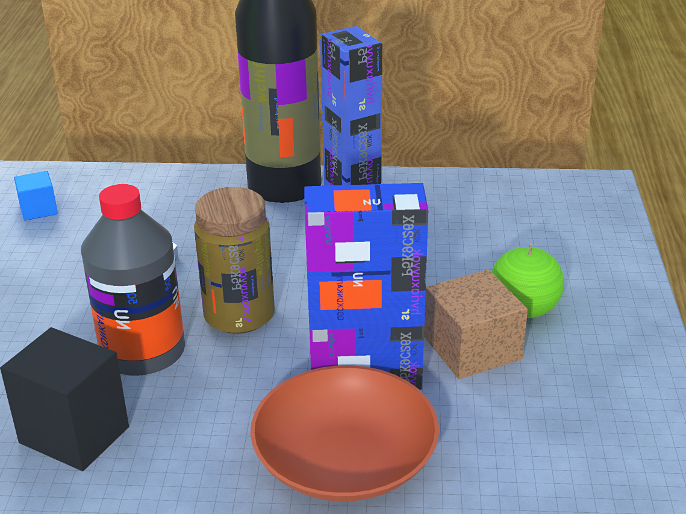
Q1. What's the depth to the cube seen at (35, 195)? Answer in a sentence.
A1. It's roughly 1.057 metres from the lens.

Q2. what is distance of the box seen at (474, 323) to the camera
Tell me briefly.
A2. Roughly 0.837 metres from the viewpoint.

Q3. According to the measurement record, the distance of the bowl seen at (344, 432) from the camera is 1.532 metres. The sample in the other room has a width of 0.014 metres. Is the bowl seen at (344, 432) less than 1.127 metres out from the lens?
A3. no

